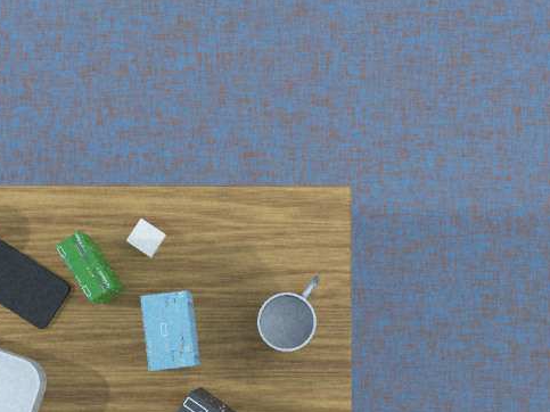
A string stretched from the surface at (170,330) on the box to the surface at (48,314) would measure 0.24 metres.
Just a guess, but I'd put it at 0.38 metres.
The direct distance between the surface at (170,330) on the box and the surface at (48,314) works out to 0.24 metres.
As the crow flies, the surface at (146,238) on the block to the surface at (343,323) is 0.29 metres.
